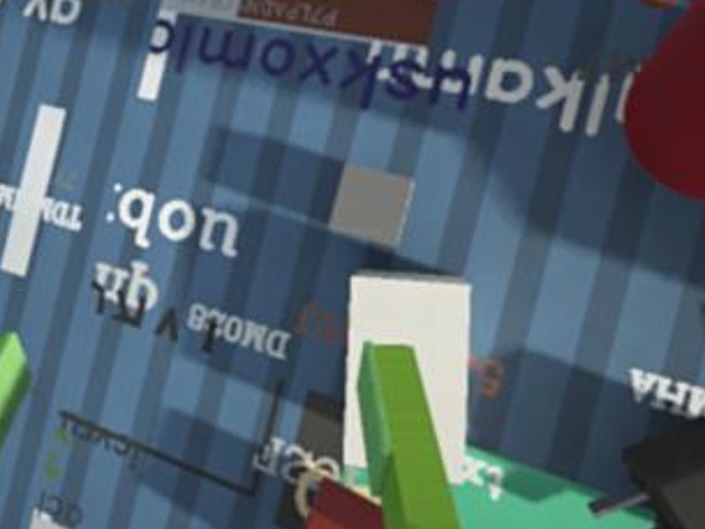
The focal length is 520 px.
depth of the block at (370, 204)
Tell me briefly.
16.6 cm or so.

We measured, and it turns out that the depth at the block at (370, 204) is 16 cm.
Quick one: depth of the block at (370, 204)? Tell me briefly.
The camera is 16 cm from the block at (370, 204).

